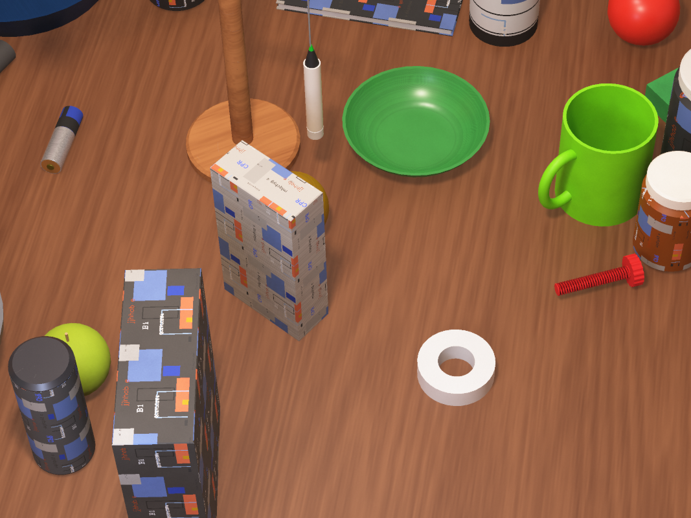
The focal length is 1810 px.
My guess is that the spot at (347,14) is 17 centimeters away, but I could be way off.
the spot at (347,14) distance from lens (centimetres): 184
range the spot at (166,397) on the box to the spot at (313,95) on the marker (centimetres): 38
